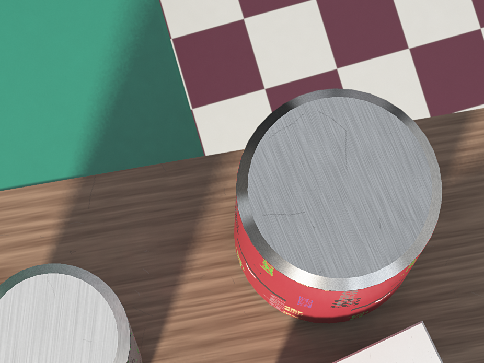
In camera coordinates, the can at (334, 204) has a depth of 76.3 cm.
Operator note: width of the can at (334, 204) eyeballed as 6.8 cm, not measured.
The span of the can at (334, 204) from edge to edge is 7.3 cm.
